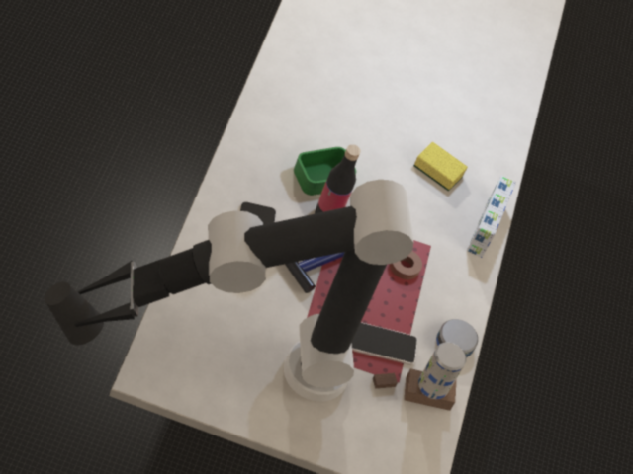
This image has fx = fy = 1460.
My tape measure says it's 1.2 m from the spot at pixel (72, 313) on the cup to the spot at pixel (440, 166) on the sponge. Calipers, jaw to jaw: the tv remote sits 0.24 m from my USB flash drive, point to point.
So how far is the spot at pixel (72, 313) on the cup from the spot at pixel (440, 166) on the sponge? 1.2 m
